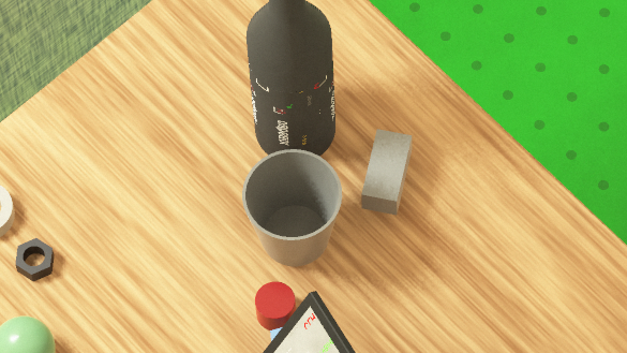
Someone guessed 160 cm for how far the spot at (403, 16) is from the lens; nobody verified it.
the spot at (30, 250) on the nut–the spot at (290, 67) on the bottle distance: 32 cm
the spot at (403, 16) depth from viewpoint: 380 cm
